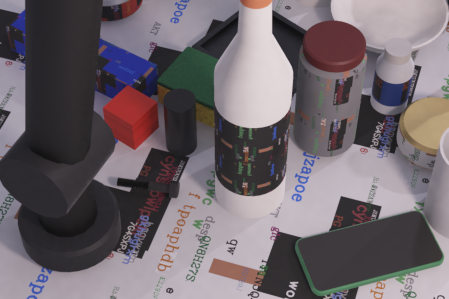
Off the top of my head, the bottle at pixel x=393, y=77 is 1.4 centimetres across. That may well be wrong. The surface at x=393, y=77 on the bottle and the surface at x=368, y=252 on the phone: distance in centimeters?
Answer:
20.9 centimetres.
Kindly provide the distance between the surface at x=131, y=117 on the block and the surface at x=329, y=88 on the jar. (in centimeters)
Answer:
22.6 centimetres.
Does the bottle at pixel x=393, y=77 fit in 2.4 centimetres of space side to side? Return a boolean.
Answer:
False
